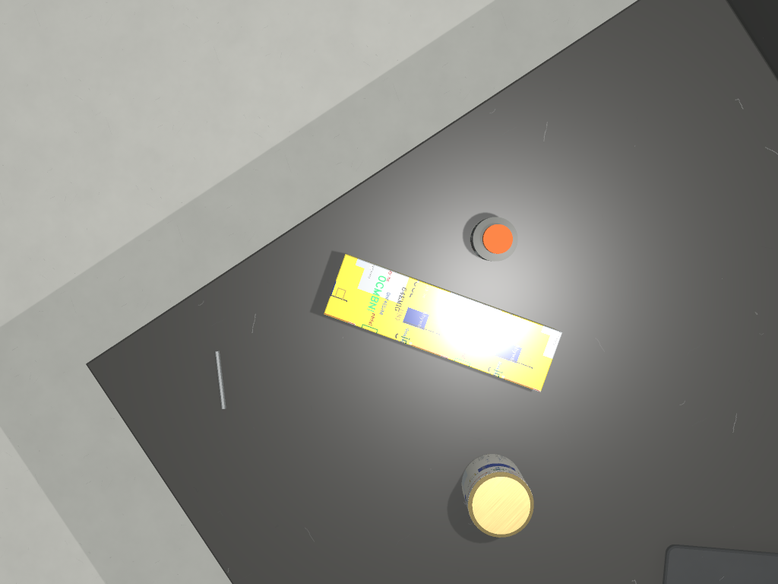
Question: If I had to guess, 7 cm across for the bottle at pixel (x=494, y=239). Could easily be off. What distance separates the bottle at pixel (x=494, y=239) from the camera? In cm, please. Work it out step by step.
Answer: Real size: about 4.9 cm
Endpoints: (469, 239), (517, 239)
Apparent size = 517 - 469 = 48 px
Focal length: about 1310 px
Distance from the camera = focal length * real size / apparent size = 1310 * 4.9 / 48 = 133.7 cm
